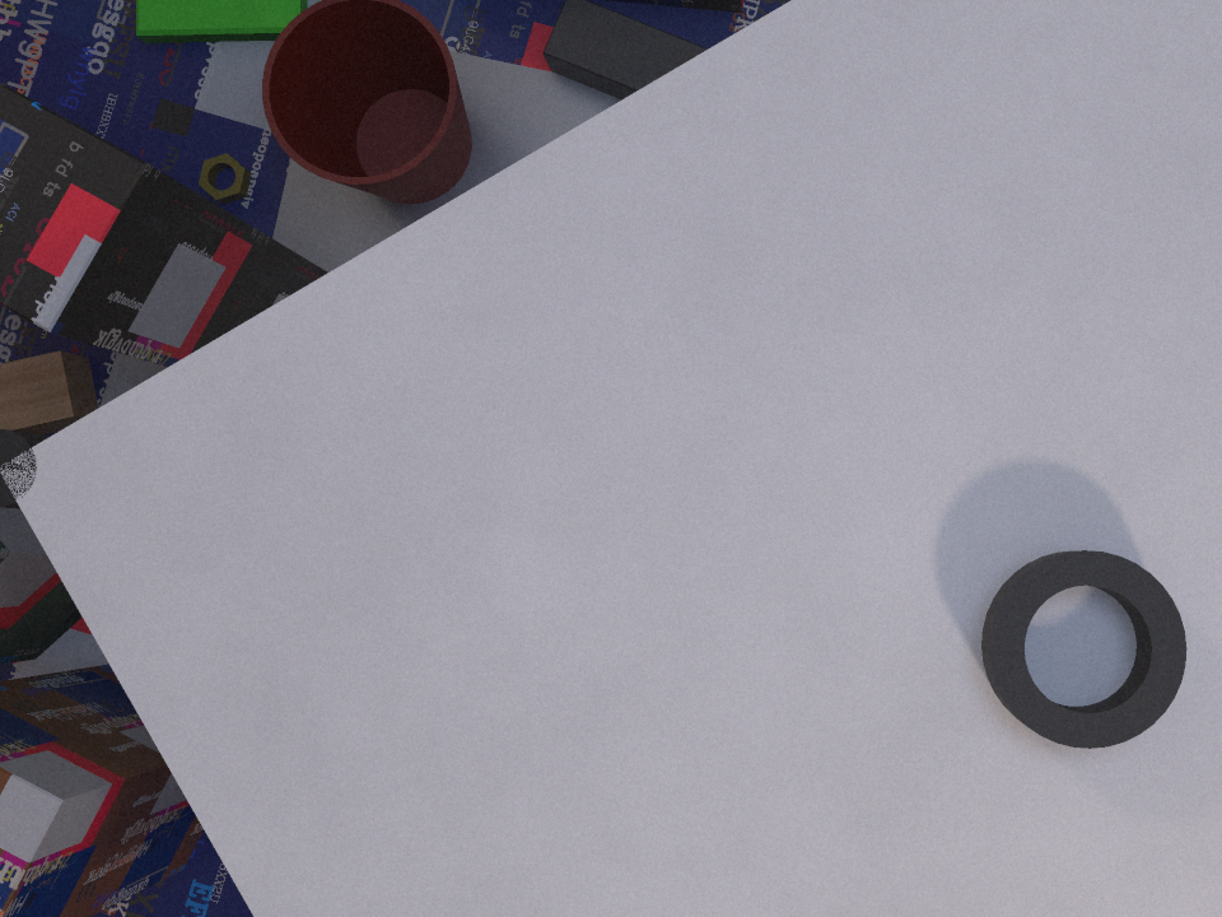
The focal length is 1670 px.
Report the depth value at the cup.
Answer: Somewhere near 764 millimeters.
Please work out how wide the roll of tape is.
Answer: 51 millimeters
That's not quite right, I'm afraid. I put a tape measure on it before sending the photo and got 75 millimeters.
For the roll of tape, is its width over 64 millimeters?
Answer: yes
